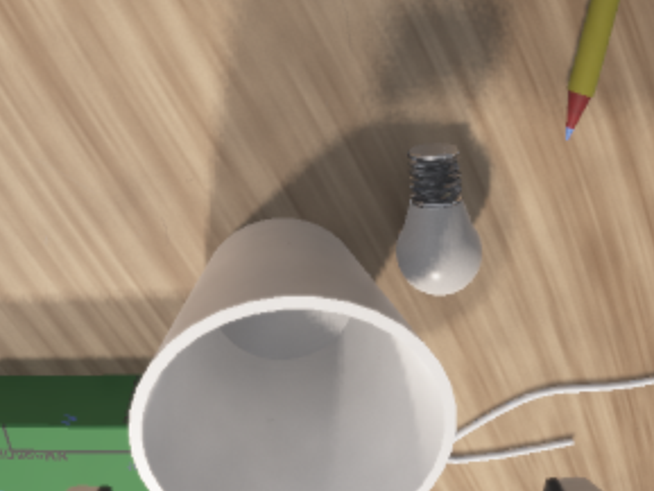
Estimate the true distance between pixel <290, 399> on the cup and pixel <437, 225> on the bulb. Around 7.8 centimetres.
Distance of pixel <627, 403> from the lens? Around 26.9 centimetres.
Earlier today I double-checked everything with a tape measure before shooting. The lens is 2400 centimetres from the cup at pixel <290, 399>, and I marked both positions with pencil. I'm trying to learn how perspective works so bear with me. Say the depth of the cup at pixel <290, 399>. 2400 centimetres can't be right. It looks like about 21.9 centimetres.
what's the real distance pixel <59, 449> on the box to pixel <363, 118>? Around 15.6 centimetres.
